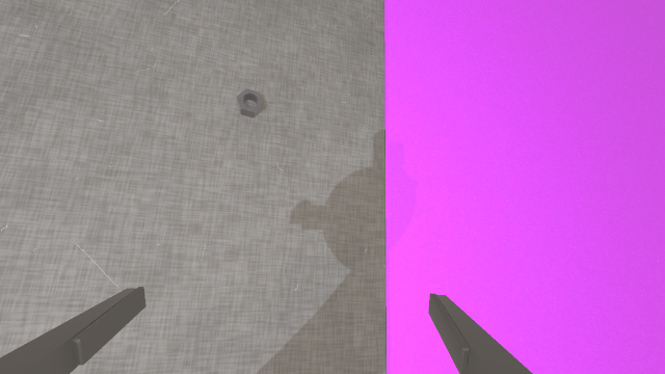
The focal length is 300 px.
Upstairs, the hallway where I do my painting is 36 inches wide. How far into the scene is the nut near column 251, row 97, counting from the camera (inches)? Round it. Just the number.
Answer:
13
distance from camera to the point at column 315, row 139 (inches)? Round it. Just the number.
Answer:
14
